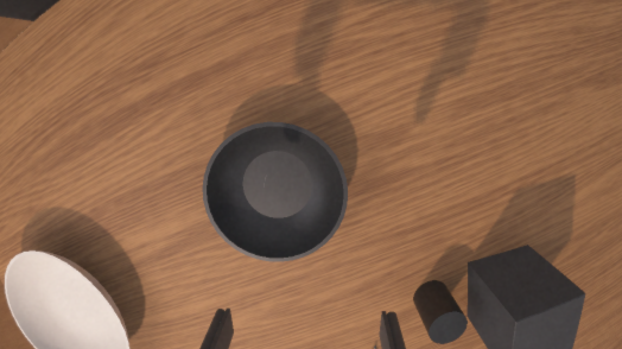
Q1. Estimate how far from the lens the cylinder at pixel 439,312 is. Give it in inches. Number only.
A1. 10

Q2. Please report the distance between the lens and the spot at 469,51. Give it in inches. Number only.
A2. 9.8

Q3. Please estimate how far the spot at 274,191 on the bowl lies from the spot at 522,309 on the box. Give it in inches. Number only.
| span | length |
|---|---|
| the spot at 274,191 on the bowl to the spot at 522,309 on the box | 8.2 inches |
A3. 8.2

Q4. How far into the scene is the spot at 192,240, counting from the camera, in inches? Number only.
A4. 11.3

